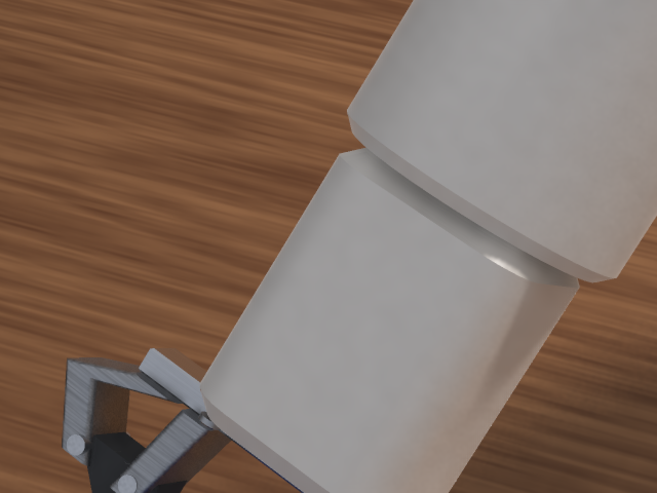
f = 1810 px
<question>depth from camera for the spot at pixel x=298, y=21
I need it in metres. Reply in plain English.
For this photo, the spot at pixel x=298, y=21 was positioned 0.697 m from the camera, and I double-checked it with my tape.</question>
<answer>The spot at pixel x=298, y=21 sits 0.697 m from the camera.</answer>
